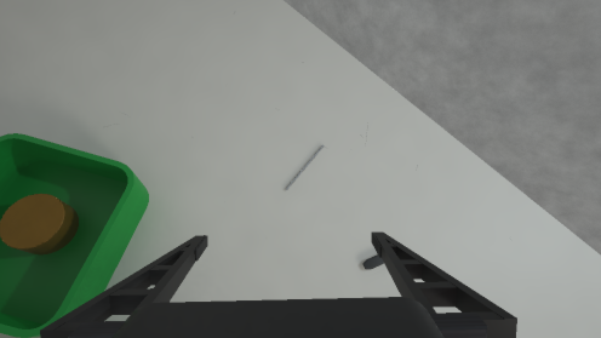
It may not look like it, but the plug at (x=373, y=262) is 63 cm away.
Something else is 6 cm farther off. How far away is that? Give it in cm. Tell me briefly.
It works out to 69 cm.
